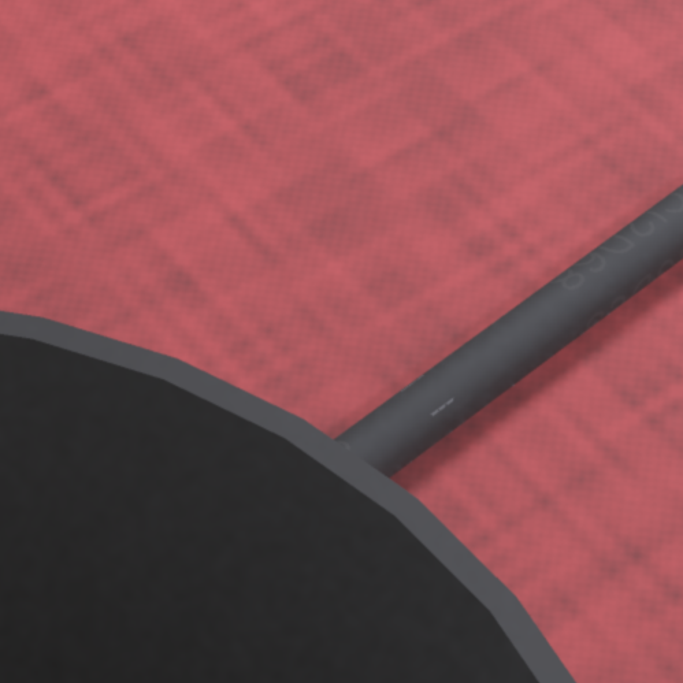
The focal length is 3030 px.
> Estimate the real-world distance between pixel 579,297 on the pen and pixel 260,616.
Approx. 11.6 cm
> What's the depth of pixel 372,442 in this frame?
Approx. 40.5 cm
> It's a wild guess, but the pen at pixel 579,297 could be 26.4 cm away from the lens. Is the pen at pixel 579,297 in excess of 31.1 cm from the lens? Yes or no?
Yes
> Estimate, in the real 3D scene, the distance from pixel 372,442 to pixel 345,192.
Approx. 5.5 cm
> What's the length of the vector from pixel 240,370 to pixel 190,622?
Approx. 10 cm
